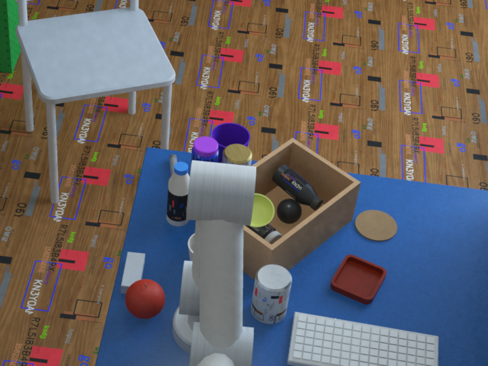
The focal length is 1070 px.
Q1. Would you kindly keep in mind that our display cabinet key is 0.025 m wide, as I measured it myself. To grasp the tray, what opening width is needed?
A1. roughly 0.1 m

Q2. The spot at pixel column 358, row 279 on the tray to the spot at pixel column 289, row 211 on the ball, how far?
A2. roughly 0.22 m

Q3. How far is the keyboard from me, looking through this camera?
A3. roughly 2.17 m

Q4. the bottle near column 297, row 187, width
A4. roughly 0.05 m

